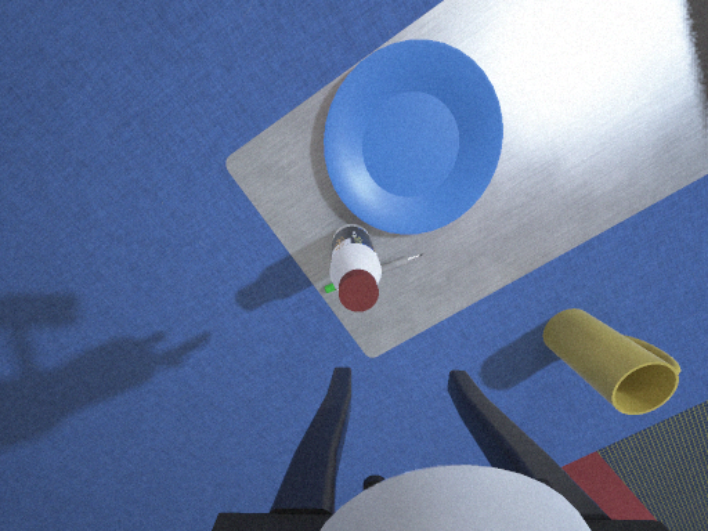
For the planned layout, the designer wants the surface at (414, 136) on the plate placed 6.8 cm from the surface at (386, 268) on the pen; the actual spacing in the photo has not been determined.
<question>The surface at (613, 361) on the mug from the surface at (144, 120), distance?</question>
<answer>54.9 cm</answer>
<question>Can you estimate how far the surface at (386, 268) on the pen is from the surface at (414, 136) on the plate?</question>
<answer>15 cm</answer>
